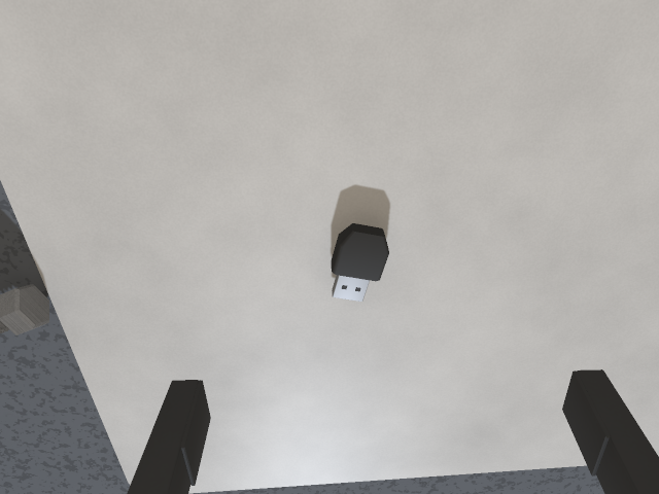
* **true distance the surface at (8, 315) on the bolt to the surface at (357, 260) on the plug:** 124 mm
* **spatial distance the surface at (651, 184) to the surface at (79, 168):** 196 mm
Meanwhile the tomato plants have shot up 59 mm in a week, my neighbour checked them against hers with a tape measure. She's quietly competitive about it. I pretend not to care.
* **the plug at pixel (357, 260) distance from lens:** 196 mm
